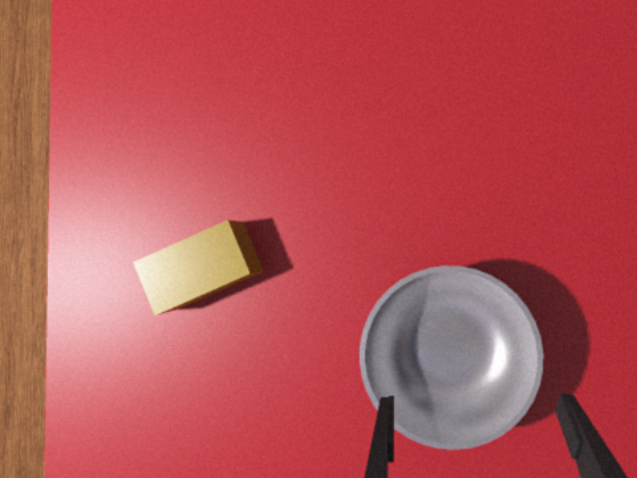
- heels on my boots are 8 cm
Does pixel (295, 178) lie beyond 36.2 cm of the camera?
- Nope
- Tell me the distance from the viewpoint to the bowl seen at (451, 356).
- About 26.8 cm
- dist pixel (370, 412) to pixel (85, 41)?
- About 30.1 cm
